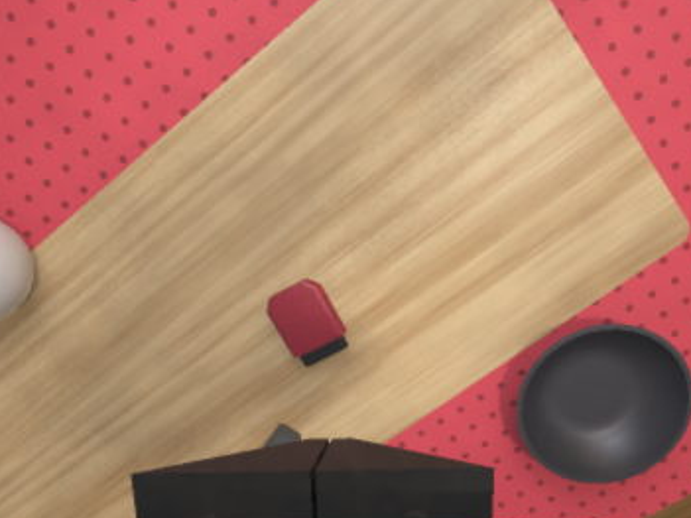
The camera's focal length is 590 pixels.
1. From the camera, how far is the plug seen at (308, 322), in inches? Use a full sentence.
The range from the camera to the plug seen at (308, 322) is 12.5 inches.
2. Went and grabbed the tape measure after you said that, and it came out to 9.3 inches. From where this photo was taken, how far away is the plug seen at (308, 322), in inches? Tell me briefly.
The plug seen at (308, 322) sits 9.3 inches from the camera.
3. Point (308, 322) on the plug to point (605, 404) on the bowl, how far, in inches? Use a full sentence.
The segment joining point (308, 322) on the plug and point (605, 404) on the bowl has a length of 5.1 inches.
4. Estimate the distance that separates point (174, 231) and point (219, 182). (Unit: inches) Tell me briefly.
From point (174, 231) to point (219, 182) it is 1.1 inches.
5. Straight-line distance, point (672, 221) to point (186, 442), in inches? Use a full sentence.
In the real scene, point (672, 221) and point (186, 442) are separated by 8.8 inches, point to point.
